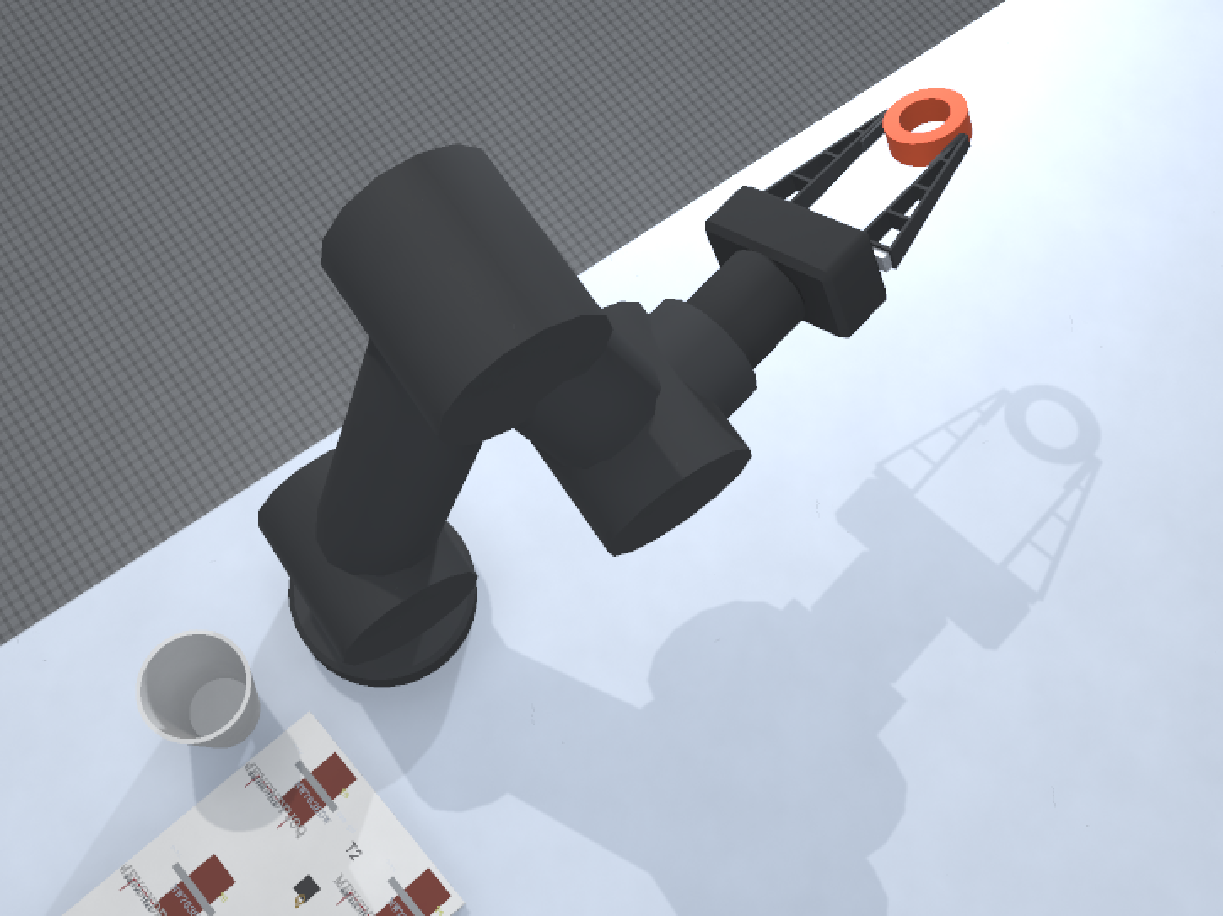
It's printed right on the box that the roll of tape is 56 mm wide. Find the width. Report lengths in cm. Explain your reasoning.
True size: about 5.6 cm (given)
So the width is 5.6 cm.
